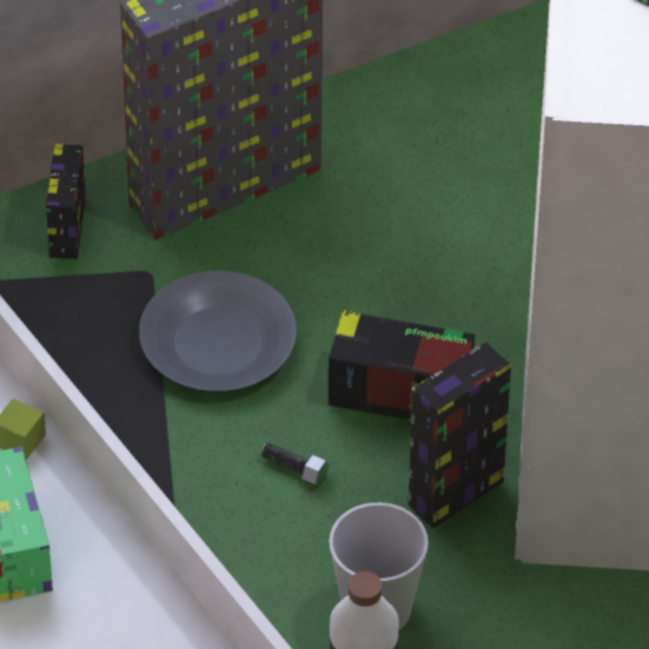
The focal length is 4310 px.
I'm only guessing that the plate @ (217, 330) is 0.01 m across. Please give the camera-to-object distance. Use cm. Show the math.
Actual span: about 15.5 cm
Opposite edges: (139, 330), (296, 330)
Span in the image = 296 - 139 = 157 px
Distance = focal length * actual span / span in the image = 4310 * 15.5 / 157 = 425.5 cm
